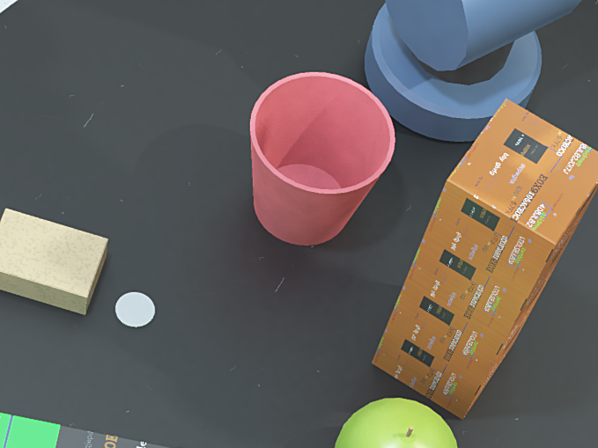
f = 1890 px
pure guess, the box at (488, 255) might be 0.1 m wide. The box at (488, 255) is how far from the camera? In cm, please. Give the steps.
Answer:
Real size ≈ 7.3 cm
Opposite edges: (427, 228), (542, 290)
Size in pixels = √((542 - 427)² + (290 - 228)²) = 131 px
Depth = focal length · real size / size in pixels = 1890 · 7.3 / 131 = 105.3 cm
